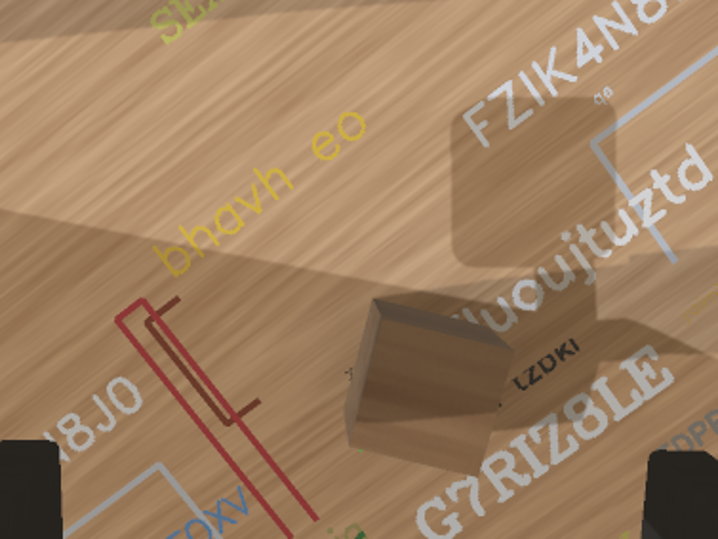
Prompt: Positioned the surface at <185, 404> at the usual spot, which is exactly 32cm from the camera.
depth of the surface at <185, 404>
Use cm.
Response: 32cm.

